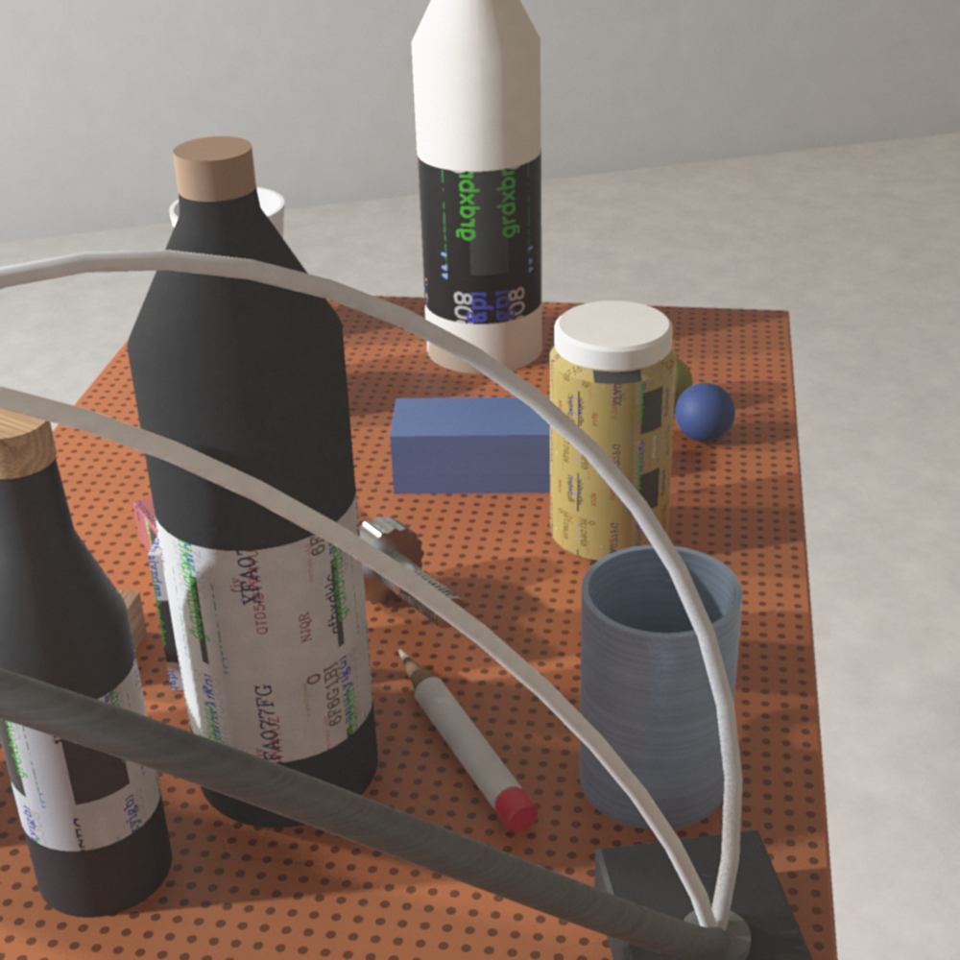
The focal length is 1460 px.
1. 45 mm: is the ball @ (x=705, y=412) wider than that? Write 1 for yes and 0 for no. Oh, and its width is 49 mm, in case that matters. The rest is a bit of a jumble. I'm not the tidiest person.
1
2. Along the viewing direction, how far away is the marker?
897 mm
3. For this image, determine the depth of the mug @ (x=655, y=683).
806 mm
